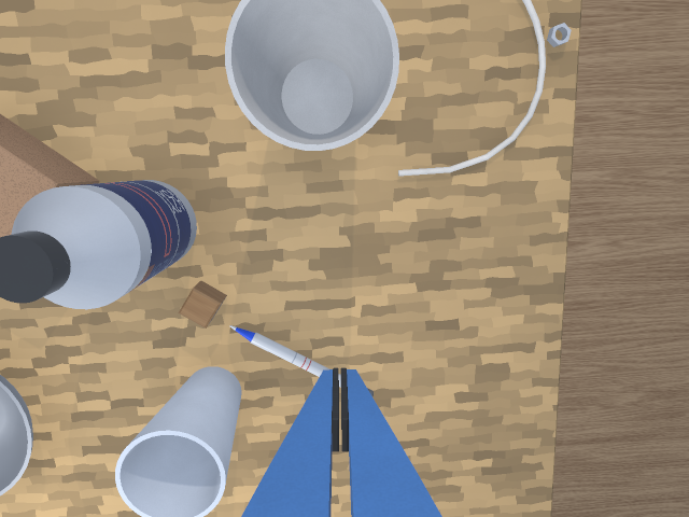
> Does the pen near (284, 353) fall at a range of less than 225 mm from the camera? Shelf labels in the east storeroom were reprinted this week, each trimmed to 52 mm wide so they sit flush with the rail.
nope
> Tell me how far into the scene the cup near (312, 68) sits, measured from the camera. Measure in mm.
304 mm
